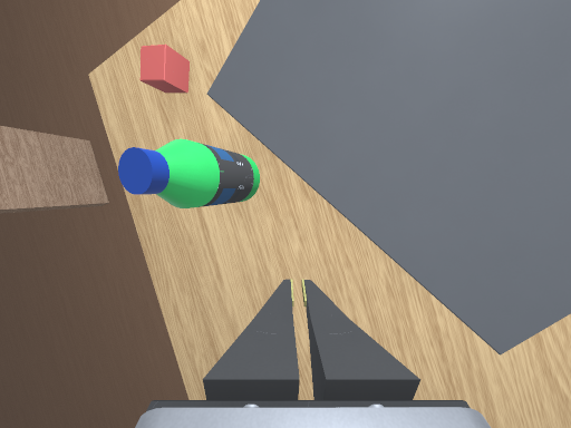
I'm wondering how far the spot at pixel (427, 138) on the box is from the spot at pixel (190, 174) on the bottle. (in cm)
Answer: 15.3 centimeters
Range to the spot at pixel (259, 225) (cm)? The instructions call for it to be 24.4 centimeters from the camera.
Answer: 25.9 centimeters
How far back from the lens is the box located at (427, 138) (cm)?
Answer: 12.4 centimeters
